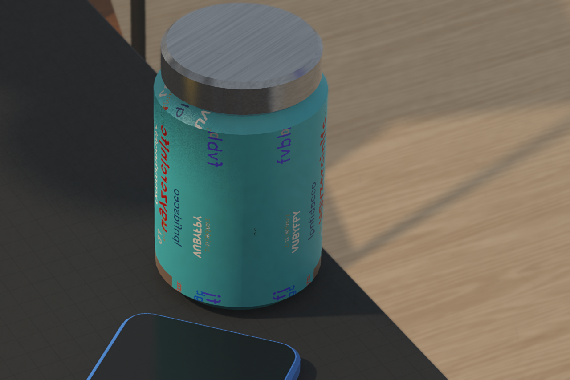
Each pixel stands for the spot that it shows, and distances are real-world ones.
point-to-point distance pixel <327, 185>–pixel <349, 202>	1.2 inches
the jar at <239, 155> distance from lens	34.5 inches
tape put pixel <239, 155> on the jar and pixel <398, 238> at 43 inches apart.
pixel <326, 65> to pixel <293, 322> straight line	49.9 inches
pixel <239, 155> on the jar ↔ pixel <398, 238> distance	43 inches
